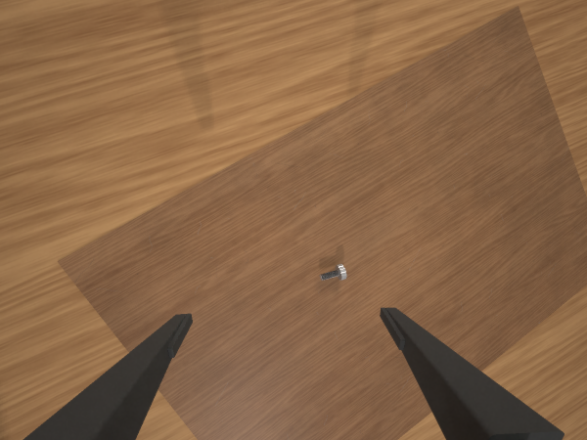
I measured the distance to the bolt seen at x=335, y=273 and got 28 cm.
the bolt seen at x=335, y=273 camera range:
28 cm
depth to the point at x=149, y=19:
24 cm
